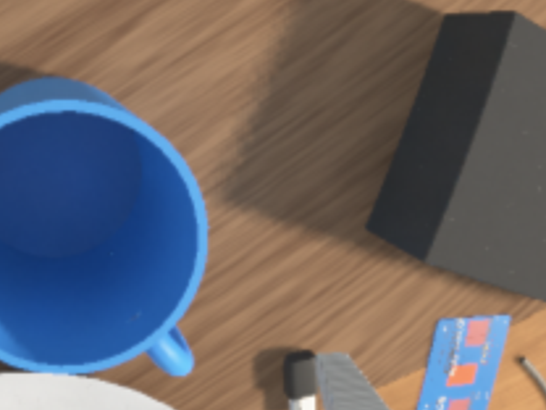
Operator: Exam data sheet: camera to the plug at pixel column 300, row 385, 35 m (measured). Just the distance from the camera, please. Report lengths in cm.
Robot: It looks closer to 35 centimetres, so I'd double-check that 35 m.
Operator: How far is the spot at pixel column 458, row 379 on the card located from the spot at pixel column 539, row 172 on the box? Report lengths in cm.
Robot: about 14.8 centimetres
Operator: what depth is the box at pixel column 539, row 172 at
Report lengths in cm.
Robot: about 31.3 centimetres
